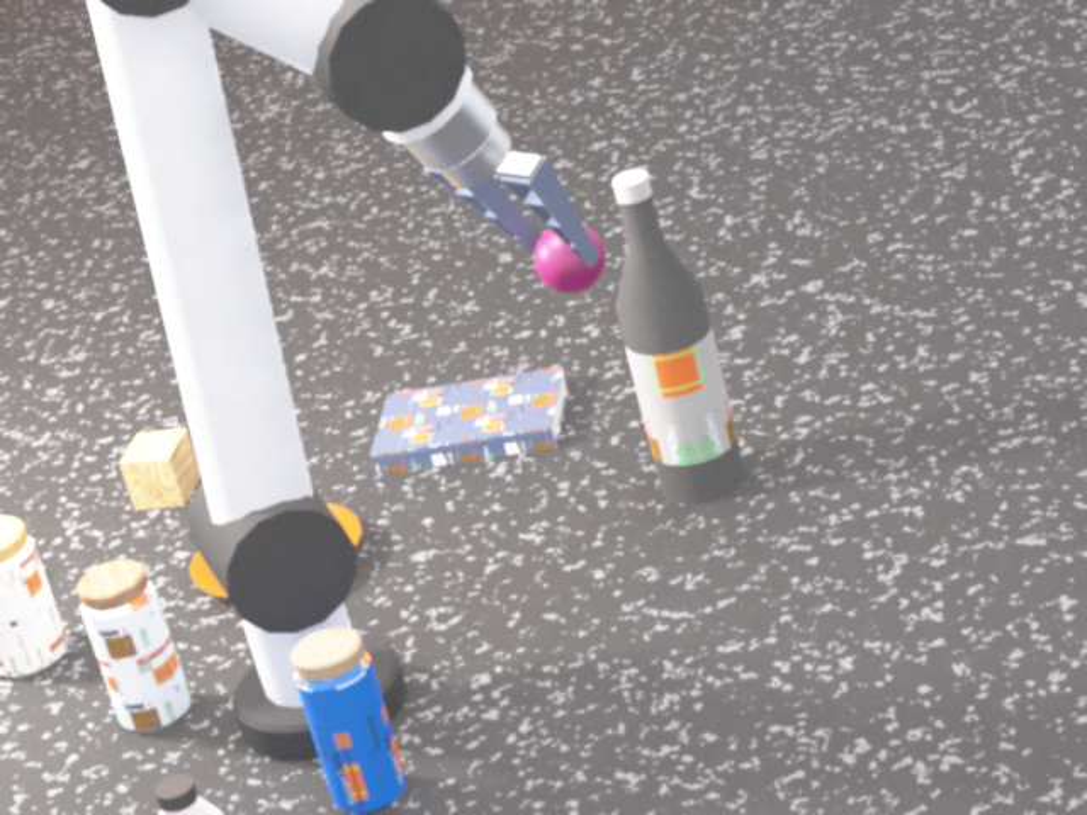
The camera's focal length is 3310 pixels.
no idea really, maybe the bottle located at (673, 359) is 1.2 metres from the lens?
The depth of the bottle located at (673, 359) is 2.8 metres.
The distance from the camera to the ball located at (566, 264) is 2.6 metres.
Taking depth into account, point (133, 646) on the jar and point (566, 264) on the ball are 0.5 metres apart.
